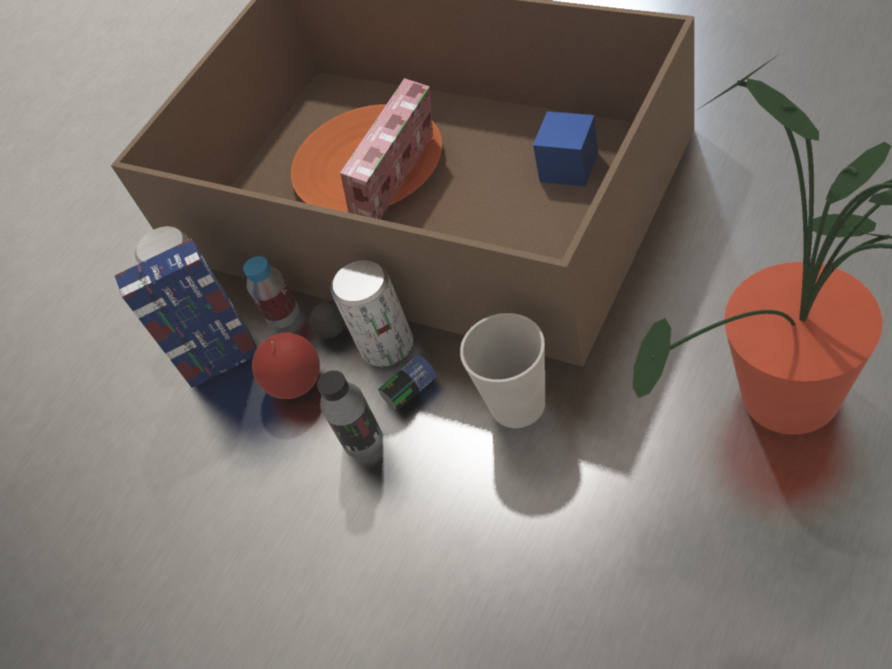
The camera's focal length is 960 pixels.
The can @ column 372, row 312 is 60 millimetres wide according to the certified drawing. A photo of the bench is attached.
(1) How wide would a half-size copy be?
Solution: 30 millimetres
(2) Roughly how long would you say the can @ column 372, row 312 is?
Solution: 123 millimetres
